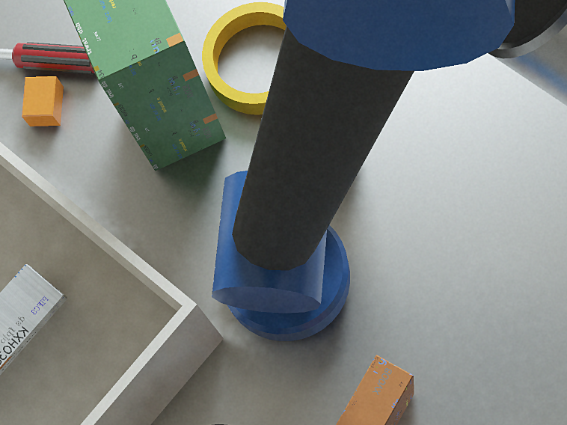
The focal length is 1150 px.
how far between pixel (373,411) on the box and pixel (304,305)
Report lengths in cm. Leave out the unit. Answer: 9
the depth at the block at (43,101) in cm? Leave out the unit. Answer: 98.7
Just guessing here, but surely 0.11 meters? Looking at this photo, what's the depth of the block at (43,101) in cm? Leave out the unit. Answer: 98.7
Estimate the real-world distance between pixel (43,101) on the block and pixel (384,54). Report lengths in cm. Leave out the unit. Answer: 61.4
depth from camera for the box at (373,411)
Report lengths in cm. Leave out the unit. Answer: 81.3
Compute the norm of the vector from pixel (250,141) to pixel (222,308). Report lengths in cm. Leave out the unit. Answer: 14.8
